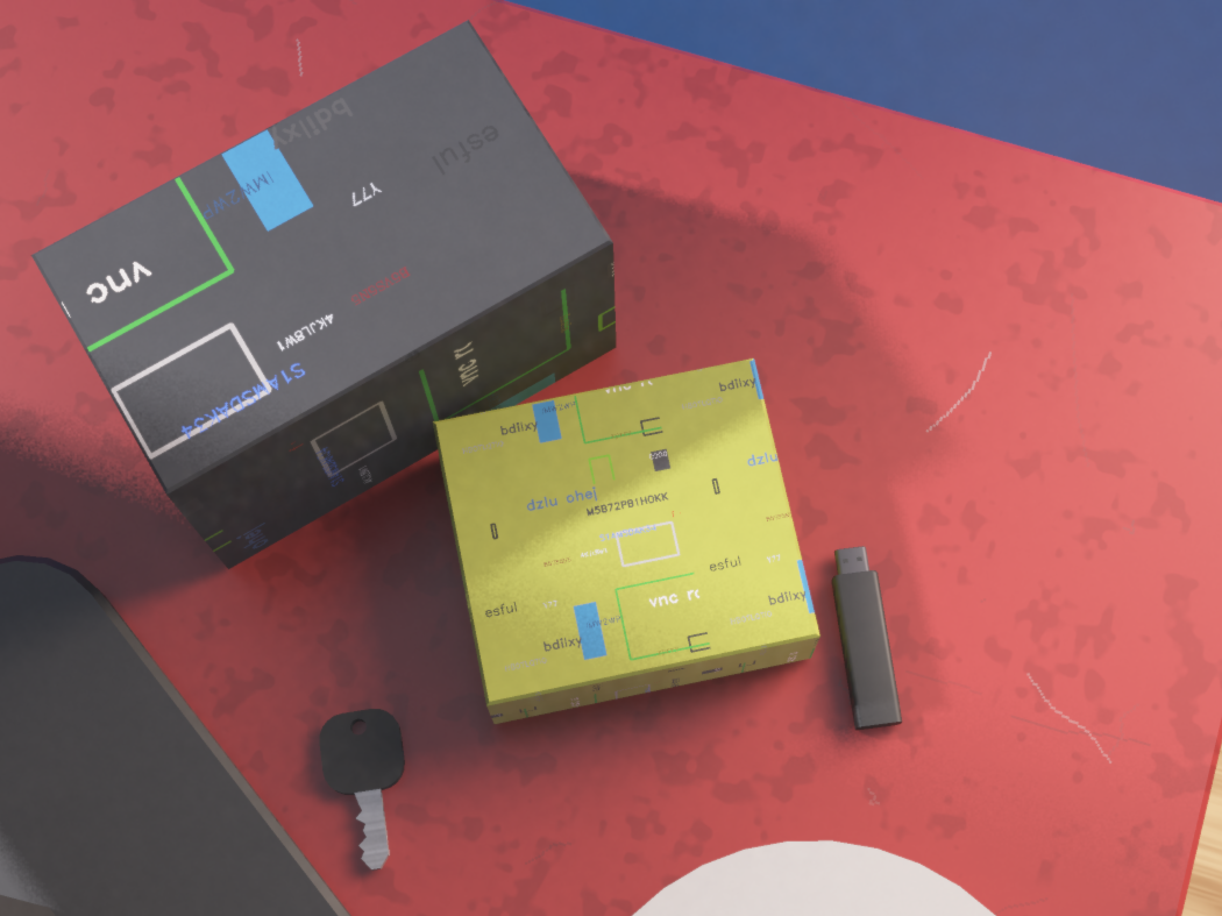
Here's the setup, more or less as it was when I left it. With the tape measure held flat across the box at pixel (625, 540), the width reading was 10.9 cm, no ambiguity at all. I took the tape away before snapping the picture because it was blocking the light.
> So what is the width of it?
10.9 cm wide.
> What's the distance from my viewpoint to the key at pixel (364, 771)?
69.1 cm from the camera.
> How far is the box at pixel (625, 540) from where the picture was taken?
Depth: 67.8 cm.
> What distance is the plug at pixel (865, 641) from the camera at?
It's 70.1 cm away.
